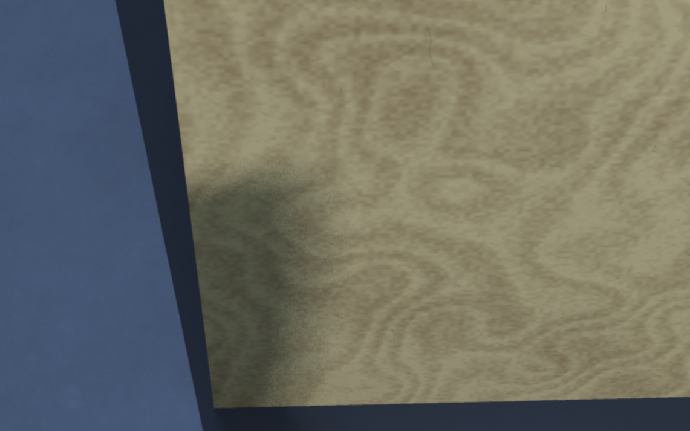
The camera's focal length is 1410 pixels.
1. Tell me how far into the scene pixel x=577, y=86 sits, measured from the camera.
I'd estimate 10.8 inches.
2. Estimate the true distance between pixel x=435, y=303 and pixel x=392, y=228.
About 1.5 inches apart.
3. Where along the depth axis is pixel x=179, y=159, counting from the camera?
Around 17.3 inches.
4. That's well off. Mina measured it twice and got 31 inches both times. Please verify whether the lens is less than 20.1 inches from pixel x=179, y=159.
nope
